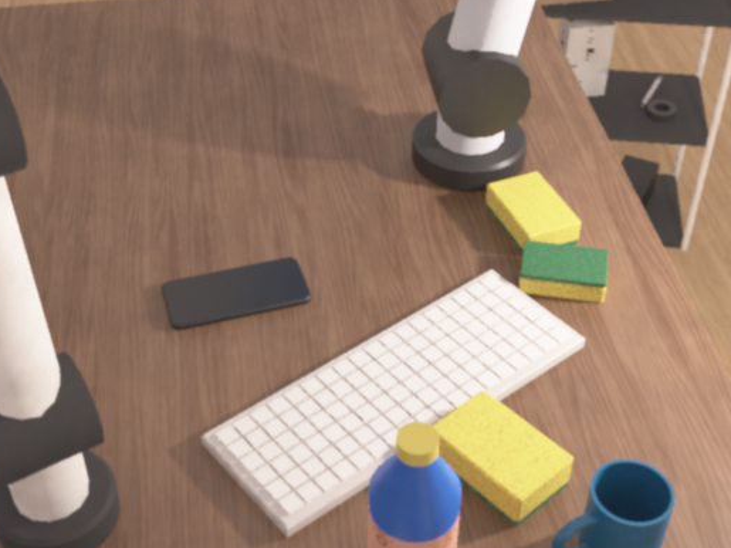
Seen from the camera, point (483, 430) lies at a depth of 40 inches.
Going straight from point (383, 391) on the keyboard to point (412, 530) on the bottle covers 10 inches.
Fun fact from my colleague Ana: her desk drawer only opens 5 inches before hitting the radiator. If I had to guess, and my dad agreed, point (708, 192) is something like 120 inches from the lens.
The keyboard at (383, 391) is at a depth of 43 inches.
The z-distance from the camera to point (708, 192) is 110 inches.
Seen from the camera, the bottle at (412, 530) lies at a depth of 33 inches.
